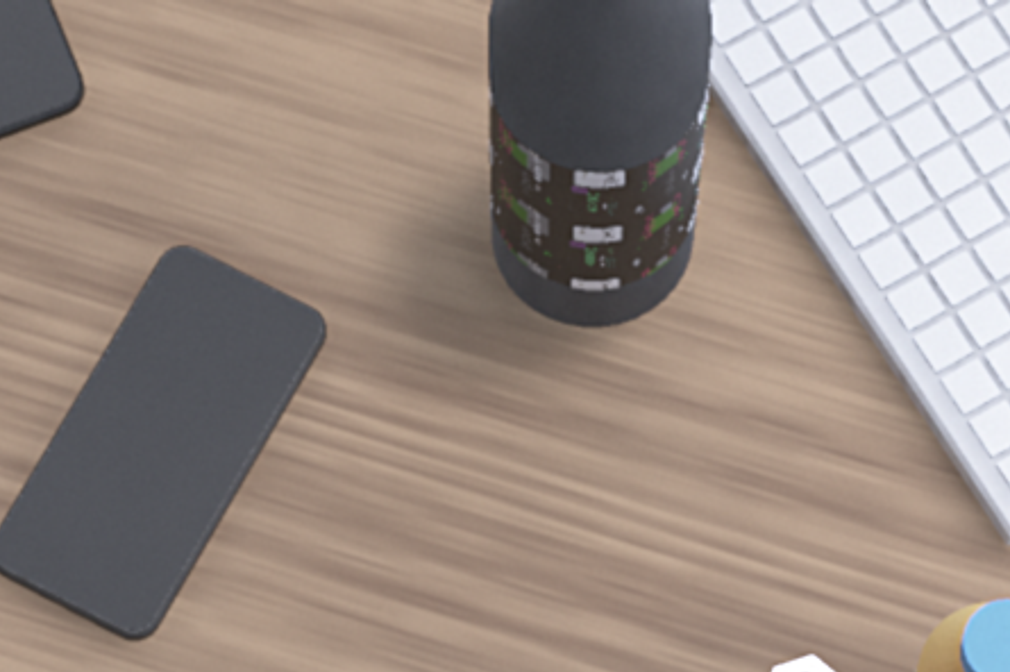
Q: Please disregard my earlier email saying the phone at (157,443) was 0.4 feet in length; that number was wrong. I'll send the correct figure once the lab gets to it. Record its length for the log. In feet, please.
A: 0.5
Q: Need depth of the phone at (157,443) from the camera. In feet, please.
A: 5.7
